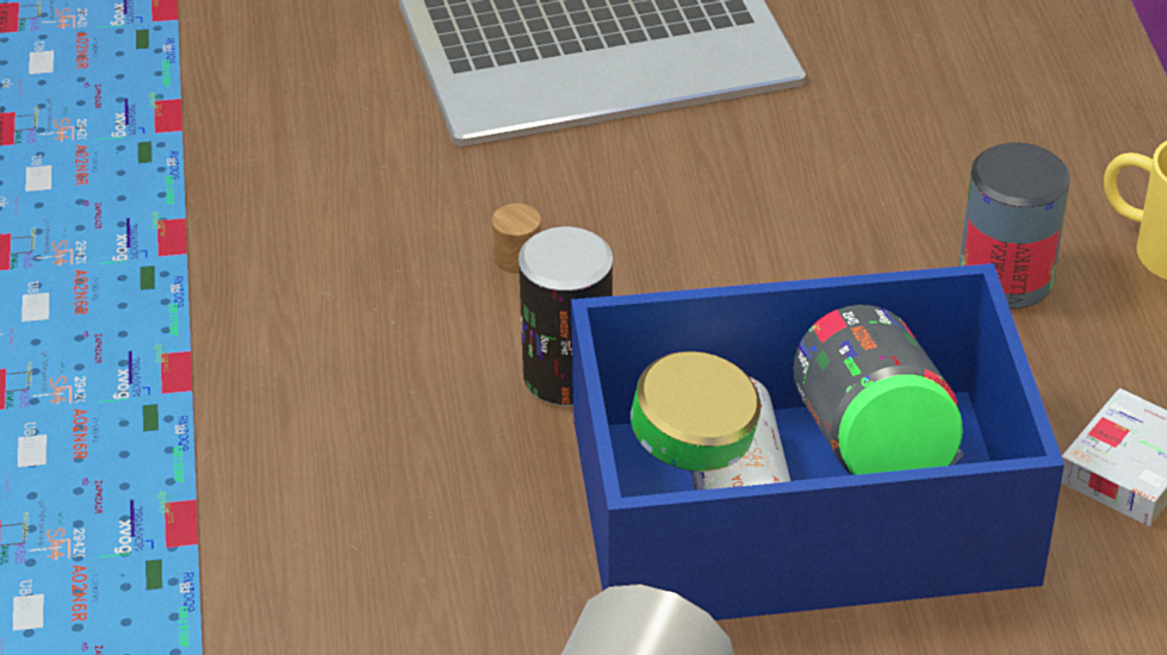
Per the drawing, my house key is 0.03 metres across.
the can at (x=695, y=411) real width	0.08 metres.
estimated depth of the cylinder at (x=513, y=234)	1.93 metres.
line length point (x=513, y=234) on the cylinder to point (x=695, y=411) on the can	0.3 metres.
